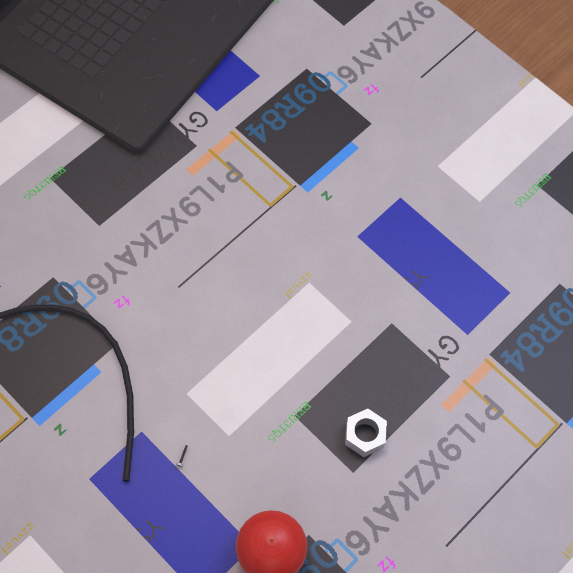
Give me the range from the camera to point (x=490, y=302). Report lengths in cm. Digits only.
119.3
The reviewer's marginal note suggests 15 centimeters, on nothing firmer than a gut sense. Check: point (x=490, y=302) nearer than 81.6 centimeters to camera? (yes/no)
no
